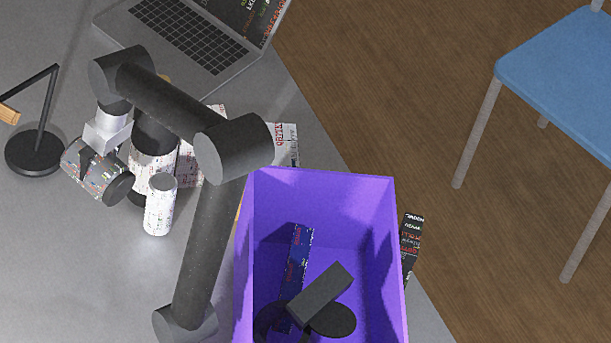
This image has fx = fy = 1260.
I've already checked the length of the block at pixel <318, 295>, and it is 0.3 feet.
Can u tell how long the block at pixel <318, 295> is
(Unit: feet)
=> 0.3 feet
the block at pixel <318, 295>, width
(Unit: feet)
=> roughly 0.1 feet
